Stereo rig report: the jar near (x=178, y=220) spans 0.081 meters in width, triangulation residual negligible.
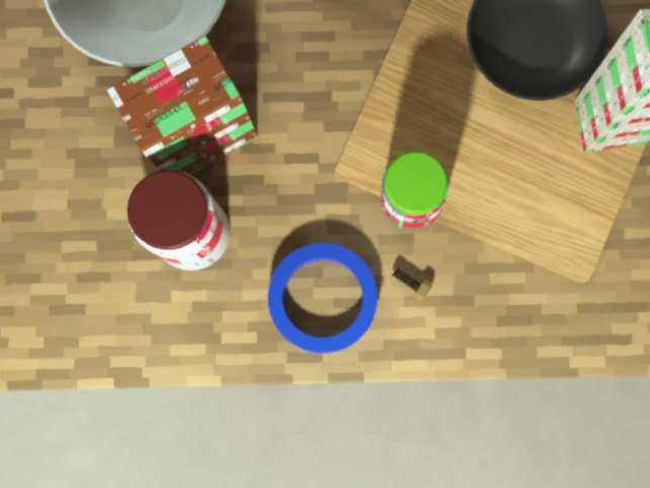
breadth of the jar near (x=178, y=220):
0.081 meters.
